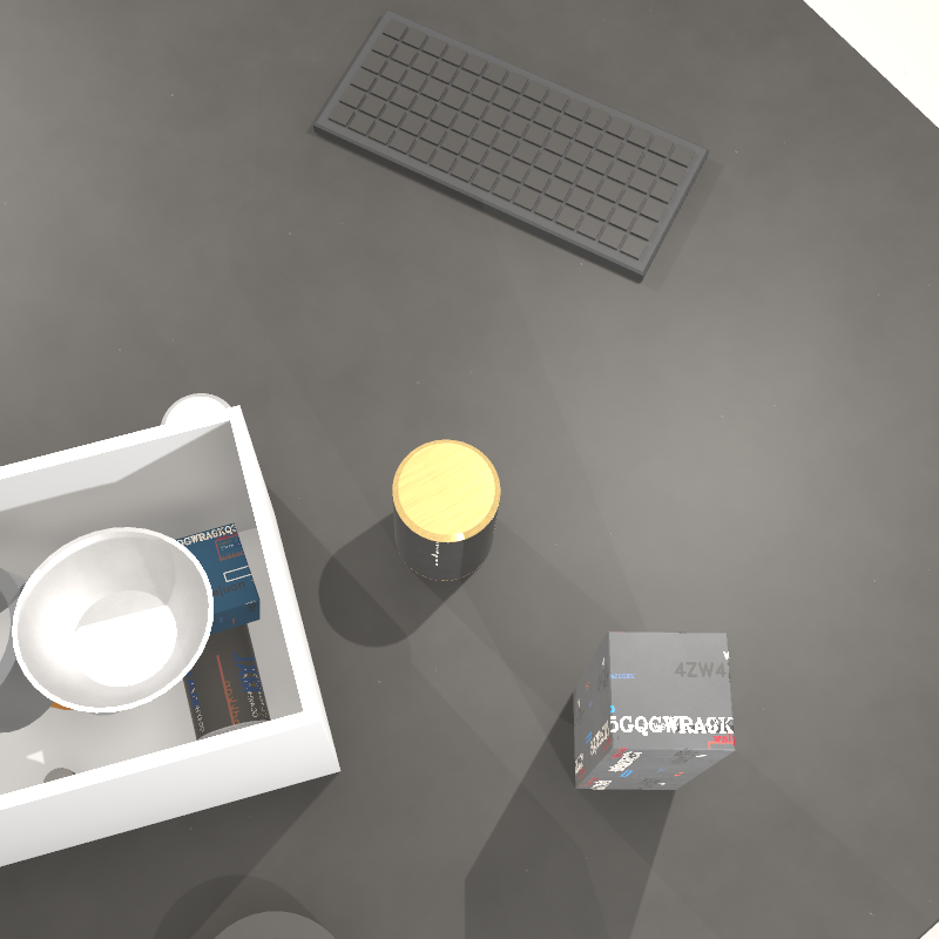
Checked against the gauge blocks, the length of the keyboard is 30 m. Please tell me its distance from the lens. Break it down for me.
30 m can't be right, so I'll go by the picture.
True size ≈ 29.8 cm
Opposite edges: (350, 67), (675, 215)
Apparent size = sqrt((675 - 350)^2 + (215 - 67)^2) = 357 px
Focal length ≈ 1400 px
Depth = focal length * true size / apparent size = 1400 * 29.8 / 357 = 116.9 cm
